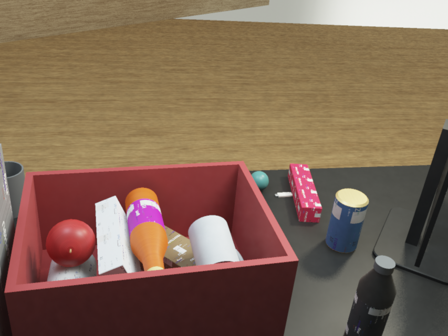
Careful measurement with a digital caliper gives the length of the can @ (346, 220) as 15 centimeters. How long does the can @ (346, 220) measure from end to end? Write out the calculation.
Real size ≈ 15.0 cm (your figure)
So the length is 15.0 cm.
